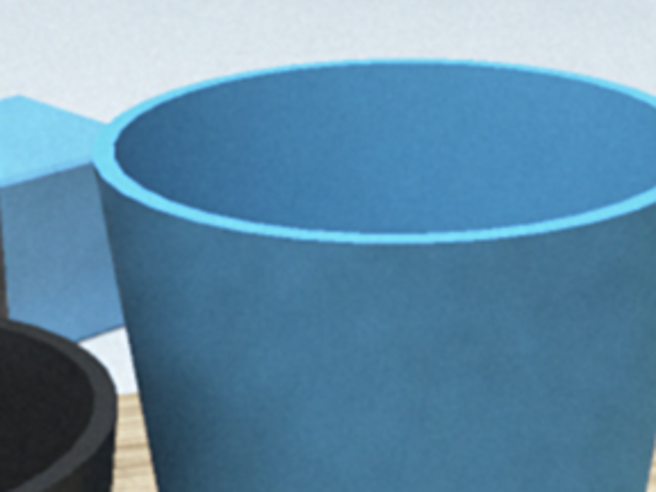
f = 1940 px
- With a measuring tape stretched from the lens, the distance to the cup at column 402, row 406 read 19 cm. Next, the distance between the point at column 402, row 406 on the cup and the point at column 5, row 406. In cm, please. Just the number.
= 4.4
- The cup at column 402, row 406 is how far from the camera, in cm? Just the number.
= 19
